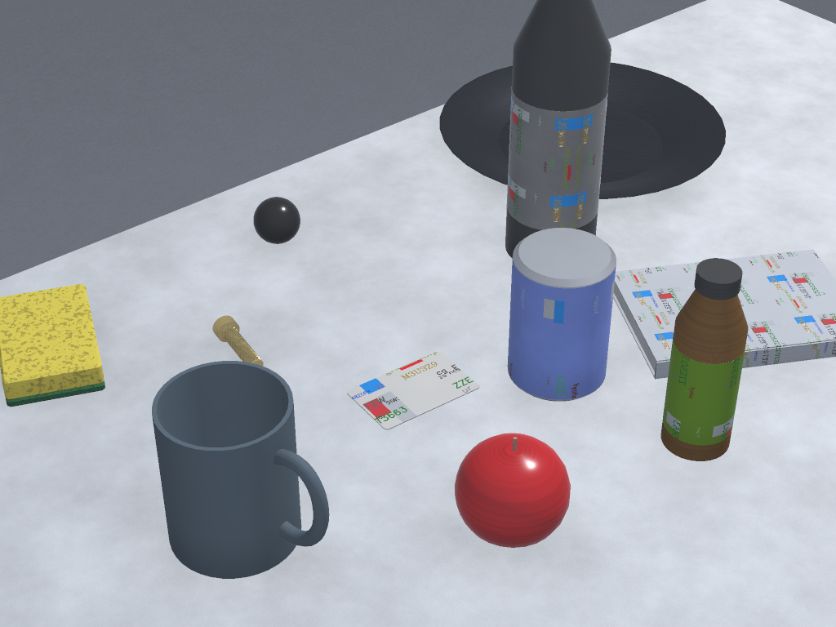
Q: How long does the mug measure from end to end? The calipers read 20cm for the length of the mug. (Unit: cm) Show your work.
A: Real size = 20.0 cm (given)
Answer: 20.0 cm
